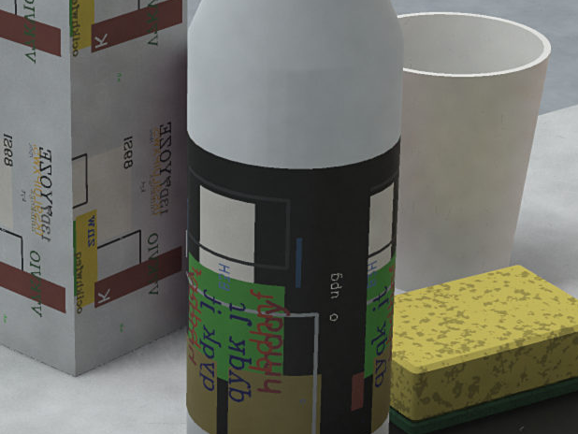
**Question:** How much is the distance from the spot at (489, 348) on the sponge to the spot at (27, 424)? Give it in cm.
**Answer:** about 18.8 cm

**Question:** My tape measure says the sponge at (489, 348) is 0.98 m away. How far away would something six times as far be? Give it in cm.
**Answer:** 588 cm

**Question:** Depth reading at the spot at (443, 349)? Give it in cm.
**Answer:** about 97.8 cm

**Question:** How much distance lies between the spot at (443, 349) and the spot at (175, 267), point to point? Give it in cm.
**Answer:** about 13.4 cm

